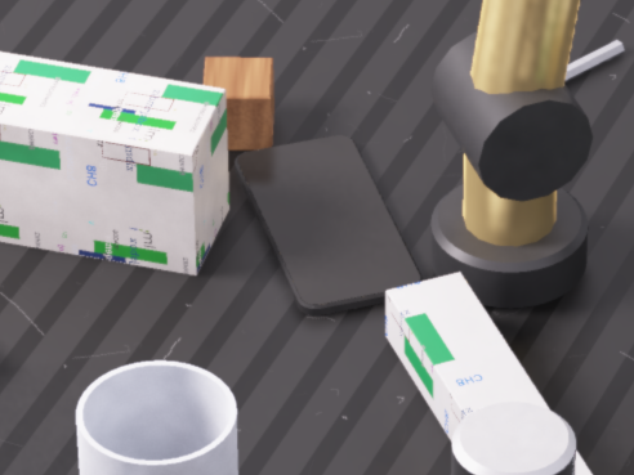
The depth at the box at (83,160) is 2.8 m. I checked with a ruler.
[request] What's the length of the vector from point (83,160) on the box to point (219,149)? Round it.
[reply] 0.1 m
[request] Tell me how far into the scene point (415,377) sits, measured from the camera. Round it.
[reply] The camera is 2.7 m from point (415,377).
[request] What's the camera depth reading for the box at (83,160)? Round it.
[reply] The stated value is 2.8 m.
